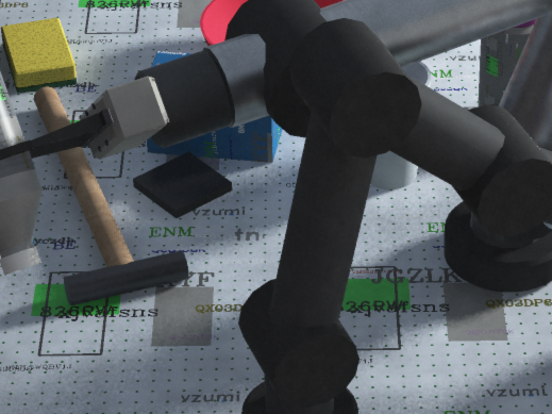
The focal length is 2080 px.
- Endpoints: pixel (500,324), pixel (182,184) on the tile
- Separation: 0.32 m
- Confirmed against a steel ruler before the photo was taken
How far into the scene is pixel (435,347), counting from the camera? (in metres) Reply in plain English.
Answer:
1.65 m from the camera.
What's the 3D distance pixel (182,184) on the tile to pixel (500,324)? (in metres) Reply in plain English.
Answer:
You said it's 0.32 m.
